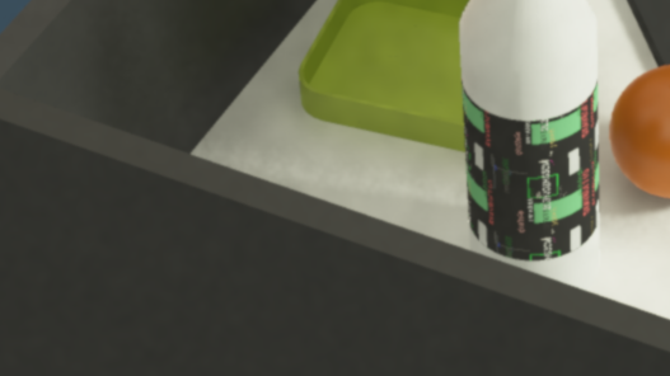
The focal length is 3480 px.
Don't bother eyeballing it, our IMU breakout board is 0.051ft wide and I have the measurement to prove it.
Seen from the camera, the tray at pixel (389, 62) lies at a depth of 7.1ft.
